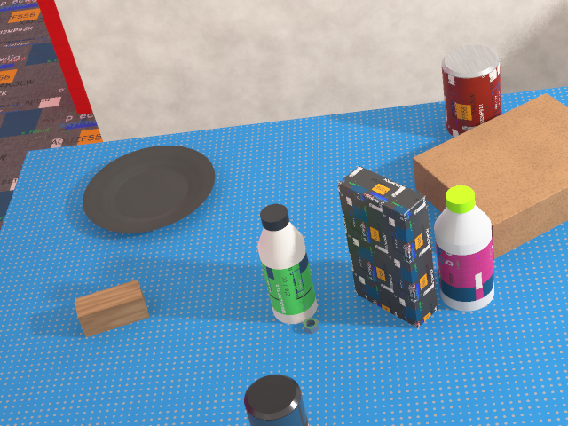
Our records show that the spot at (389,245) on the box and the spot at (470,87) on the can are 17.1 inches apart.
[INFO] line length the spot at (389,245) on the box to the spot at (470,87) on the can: 17.1 inches
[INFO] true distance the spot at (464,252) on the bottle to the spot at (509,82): 44 inches
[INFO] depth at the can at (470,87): 70.7 inches
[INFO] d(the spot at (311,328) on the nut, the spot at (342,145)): 18.3 inches
